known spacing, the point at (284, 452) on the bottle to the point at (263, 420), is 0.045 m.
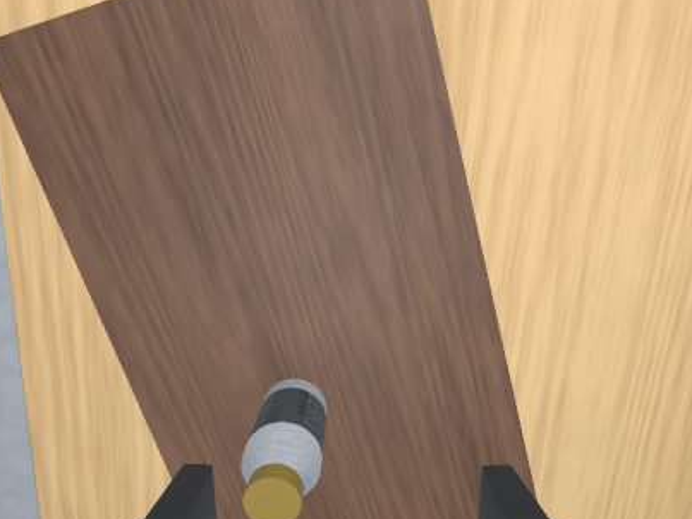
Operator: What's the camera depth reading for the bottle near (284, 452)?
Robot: Roughly 0.325 m
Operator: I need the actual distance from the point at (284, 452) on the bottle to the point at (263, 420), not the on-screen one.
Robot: 0.045 m
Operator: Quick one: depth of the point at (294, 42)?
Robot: Roughly 0.385 m
